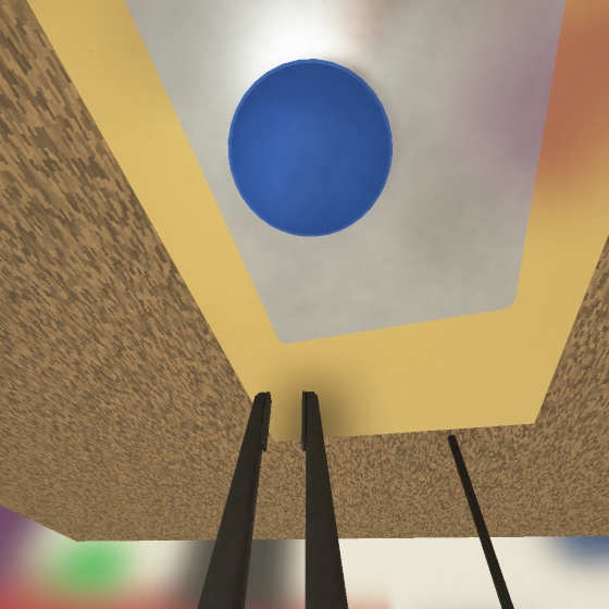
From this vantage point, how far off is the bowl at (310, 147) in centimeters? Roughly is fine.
Looks like 36 cm.

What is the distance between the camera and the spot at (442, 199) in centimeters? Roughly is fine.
Approximately 39 cm.

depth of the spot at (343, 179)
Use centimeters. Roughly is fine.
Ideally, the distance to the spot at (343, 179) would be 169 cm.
The depth is 38 cm.

